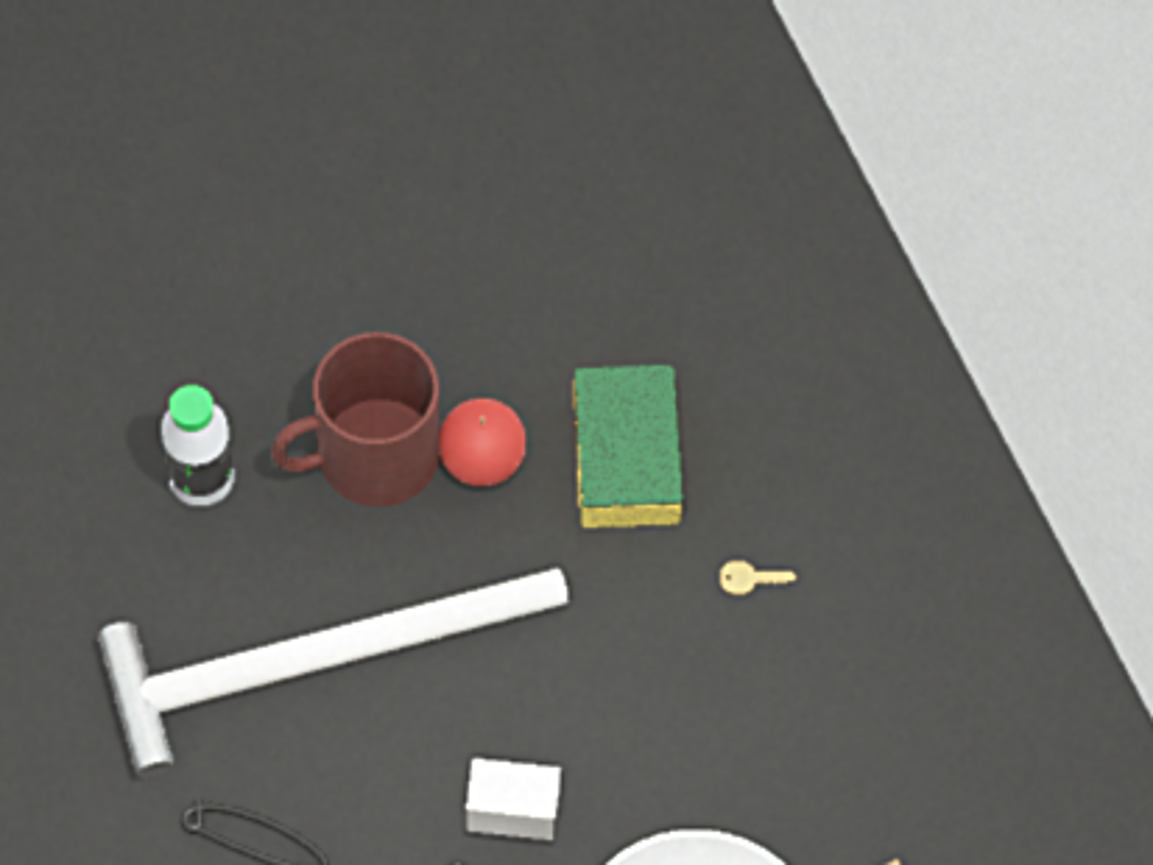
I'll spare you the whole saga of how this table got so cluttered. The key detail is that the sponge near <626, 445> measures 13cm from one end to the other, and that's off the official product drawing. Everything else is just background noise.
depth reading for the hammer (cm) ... 323
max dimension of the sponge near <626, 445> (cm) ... 13
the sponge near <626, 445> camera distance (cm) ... 328
